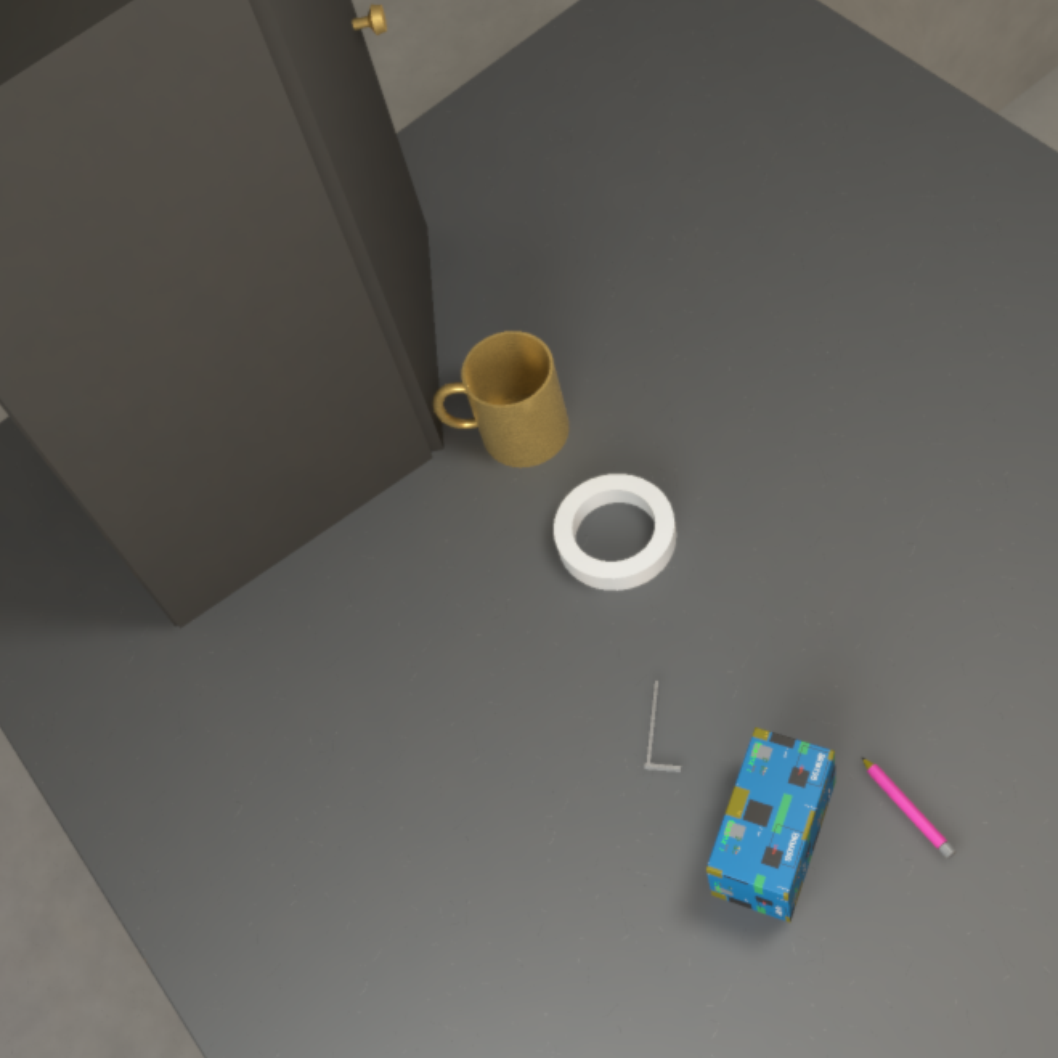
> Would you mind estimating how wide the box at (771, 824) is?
7cm
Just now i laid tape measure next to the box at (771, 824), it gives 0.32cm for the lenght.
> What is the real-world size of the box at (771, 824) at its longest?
I think there's been a mix-up: it looks like 14cm, not 0.32cm.
